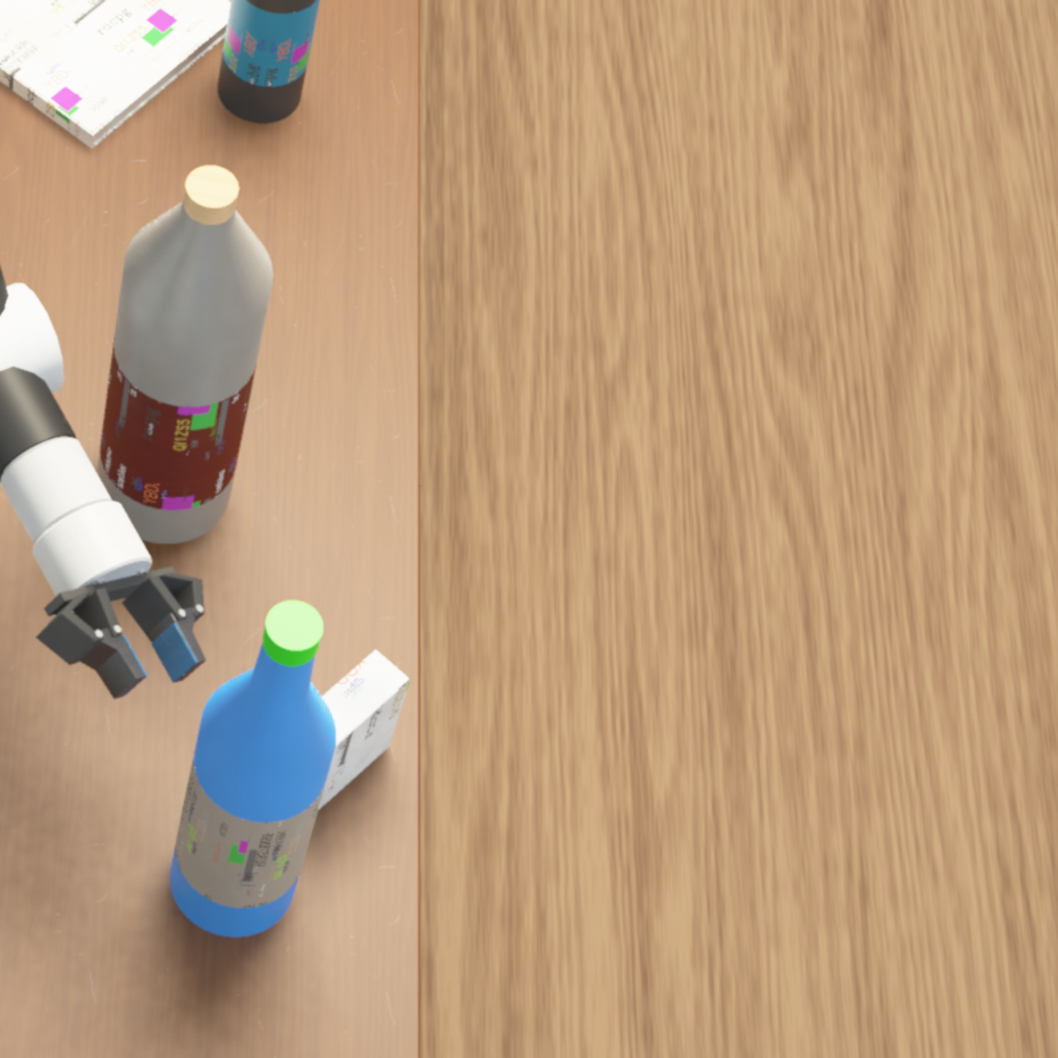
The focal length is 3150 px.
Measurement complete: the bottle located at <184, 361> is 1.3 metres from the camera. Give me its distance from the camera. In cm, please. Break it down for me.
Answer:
Distance from the camera = 130.0 cm (given)
There's nothing to calculate: the depth is 130.0 cm.
